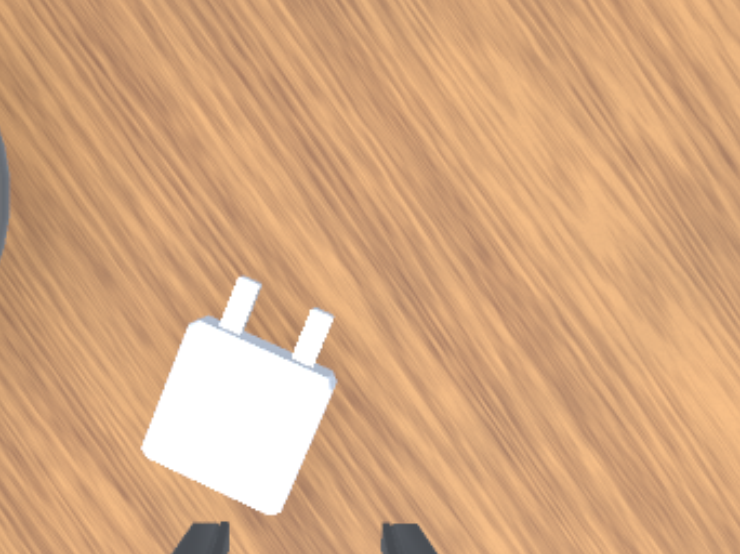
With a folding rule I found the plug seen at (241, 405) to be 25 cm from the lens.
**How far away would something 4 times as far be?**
100 cm.

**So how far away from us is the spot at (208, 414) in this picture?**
25.1 cm.

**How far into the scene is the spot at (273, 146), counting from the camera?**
25.4 cm.

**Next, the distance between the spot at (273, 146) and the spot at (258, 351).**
6.8 cm.

